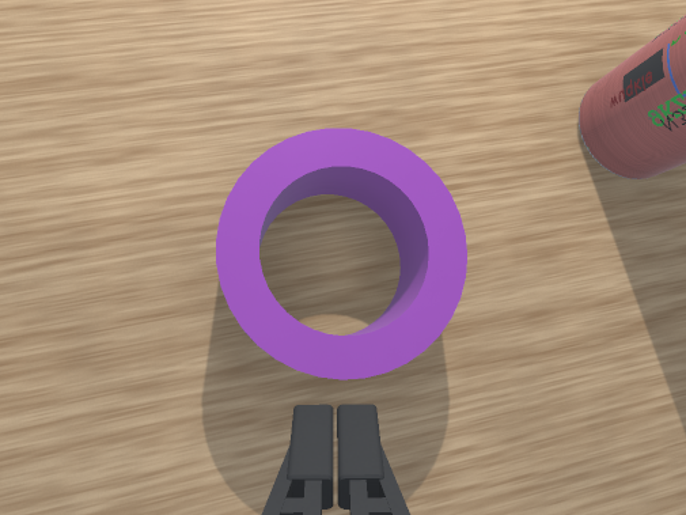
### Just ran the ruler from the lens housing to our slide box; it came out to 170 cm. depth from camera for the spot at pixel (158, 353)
26.5 cm.

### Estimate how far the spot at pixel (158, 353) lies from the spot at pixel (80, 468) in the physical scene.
6.1 cm.

